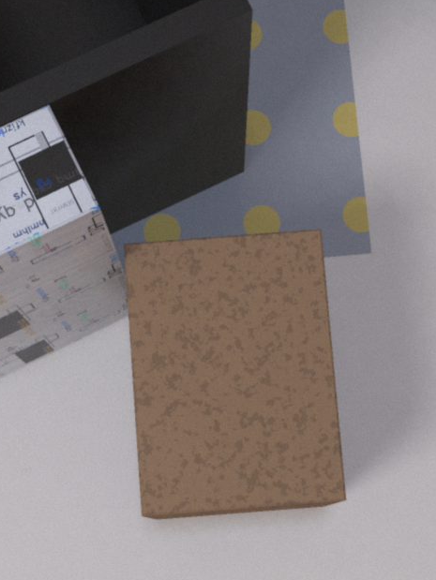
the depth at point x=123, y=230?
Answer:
21.3 inches
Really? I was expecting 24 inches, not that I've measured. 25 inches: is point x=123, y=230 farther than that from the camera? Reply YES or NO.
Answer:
NO
